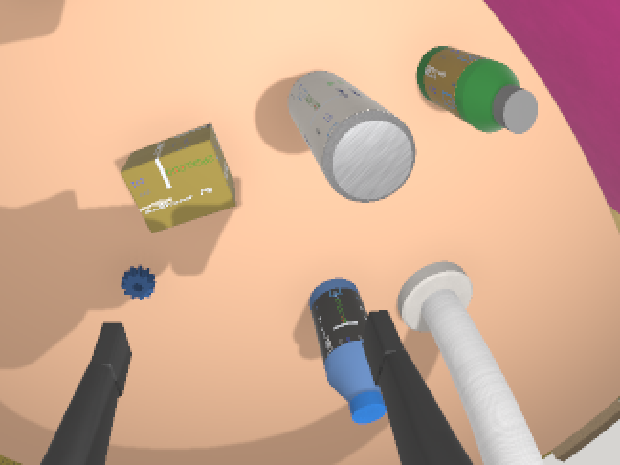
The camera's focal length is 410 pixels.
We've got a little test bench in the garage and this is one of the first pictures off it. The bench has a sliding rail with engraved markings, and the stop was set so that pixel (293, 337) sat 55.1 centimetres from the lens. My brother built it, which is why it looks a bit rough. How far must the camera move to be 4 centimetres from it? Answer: 51.1 centimetres.
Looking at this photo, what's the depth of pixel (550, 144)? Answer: 46.3 centimetres.
